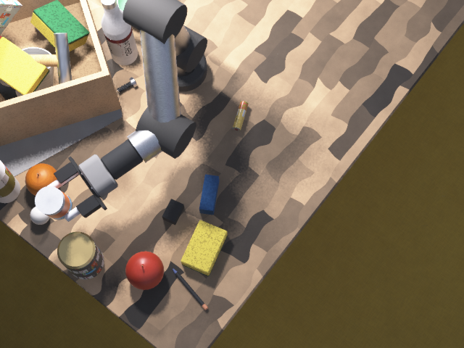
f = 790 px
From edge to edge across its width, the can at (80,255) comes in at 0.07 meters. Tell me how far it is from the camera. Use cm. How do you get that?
Actual size = 7.0 cm (from the question)
Edges: (67, 268), (94, 242)
Size in pixels = sqrt((94 - 67)**2 + (268 - 242)**2) = 37 px
Depth = focal length * actual size / size in pixels = 790 * 7.0 / 37 = 149.5 cm
